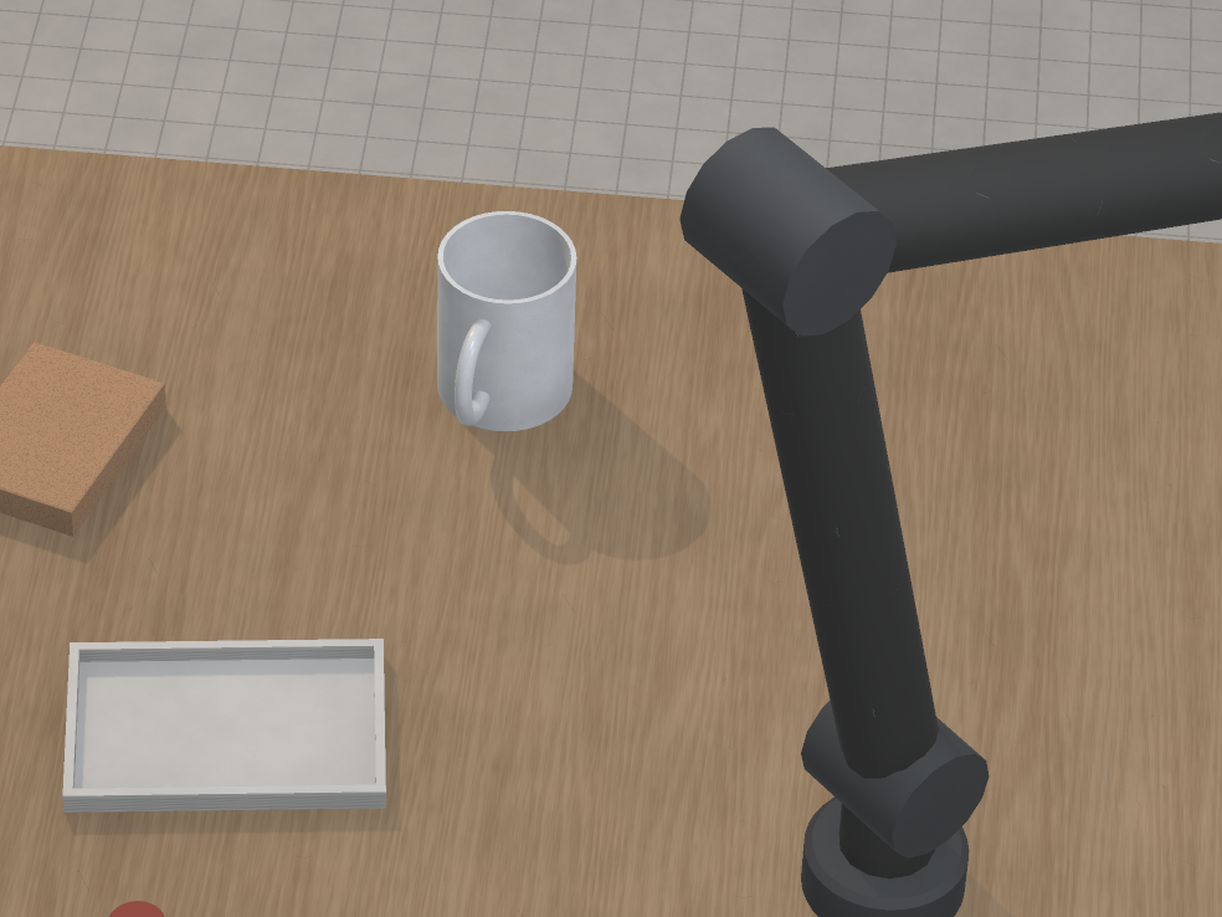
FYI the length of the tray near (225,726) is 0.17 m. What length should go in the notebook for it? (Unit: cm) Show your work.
Real size ≈ 17.0 cm (as stated)
No estimate is needed, so the answer is 17.0 cm.
